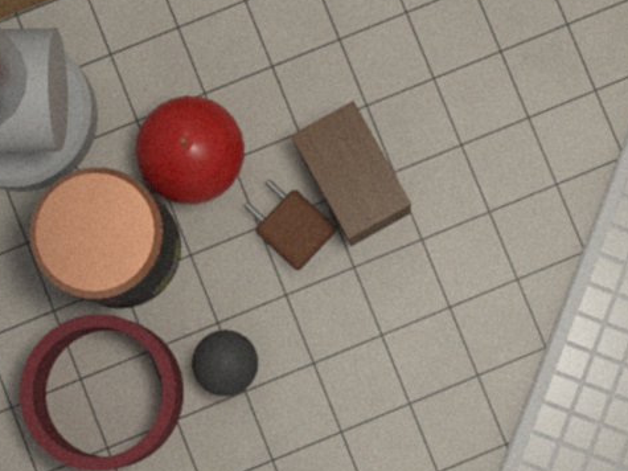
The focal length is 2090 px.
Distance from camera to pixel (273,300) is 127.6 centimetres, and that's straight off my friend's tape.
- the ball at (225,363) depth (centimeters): 123.4
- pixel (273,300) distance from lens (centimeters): 127.6
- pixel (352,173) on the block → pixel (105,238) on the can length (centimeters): 15.3
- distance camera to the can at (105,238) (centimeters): 117.3
